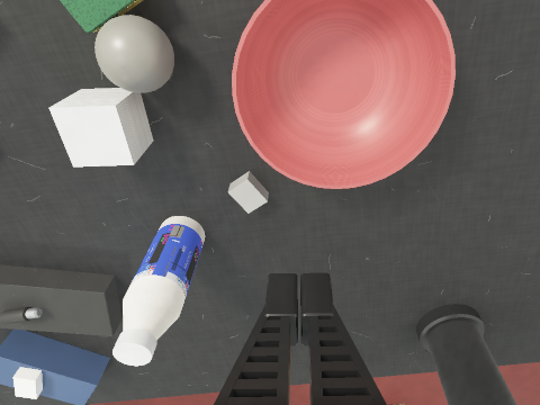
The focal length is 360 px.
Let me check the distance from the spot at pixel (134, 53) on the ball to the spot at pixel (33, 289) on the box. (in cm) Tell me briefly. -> Looks like 32.3 cm.
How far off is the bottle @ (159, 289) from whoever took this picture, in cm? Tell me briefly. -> Around 32.6 cm.
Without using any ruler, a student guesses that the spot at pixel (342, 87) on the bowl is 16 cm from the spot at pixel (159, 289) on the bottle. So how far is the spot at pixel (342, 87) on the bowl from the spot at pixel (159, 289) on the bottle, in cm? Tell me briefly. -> Somewhere around 24.1 cm.
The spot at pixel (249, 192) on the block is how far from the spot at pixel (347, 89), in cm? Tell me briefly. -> Around 13.8 cm.
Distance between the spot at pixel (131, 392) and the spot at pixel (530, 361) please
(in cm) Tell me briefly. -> Somewhere around 63.8 cm.
